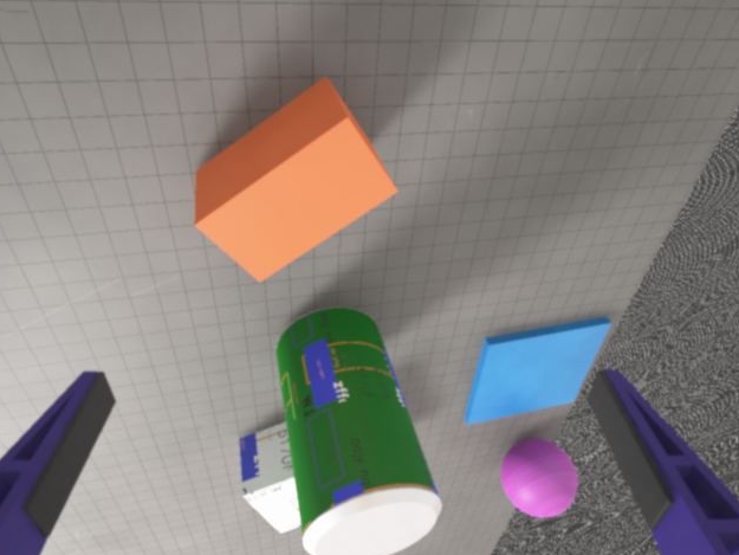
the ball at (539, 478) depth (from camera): 0.429m
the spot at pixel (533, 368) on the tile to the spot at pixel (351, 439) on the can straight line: 0.208m
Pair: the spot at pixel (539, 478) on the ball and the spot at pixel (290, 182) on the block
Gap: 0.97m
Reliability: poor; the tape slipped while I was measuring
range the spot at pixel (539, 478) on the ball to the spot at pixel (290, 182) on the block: 0.363m
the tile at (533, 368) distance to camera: 0.387m
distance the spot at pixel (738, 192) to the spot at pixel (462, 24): 1.771m
